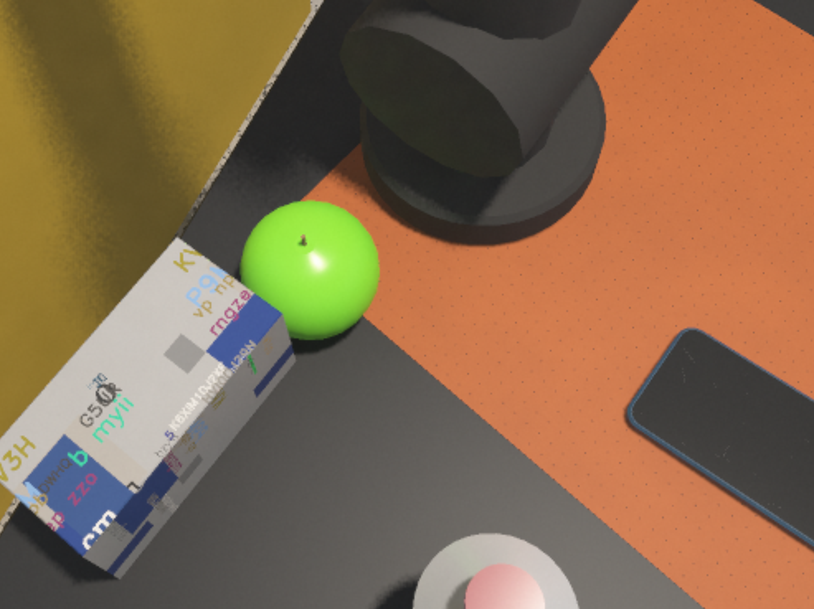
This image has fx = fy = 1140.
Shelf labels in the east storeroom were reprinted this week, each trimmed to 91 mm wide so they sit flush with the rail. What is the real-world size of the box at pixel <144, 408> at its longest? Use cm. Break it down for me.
Depth ≈ 57.1 cm
Opposite edges: (46, 524), (250, 291)
Size in the image = √((250 - 46)² + (524 - 291)²) = 310 px
Physical size = depth × size in the image / focal length = 57.1 × 310 / 1140 = 15.5 cm
